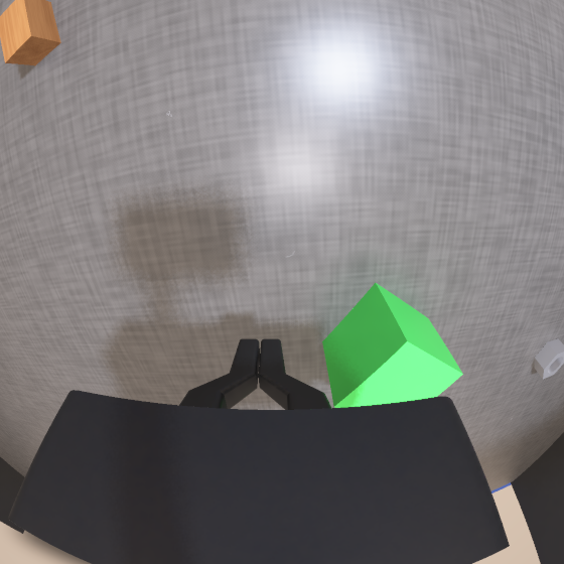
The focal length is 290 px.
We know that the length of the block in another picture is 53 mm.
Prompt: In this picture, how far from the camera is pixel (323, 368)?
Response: 213 mm.

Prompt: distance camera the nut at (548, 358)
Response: 209 mm.

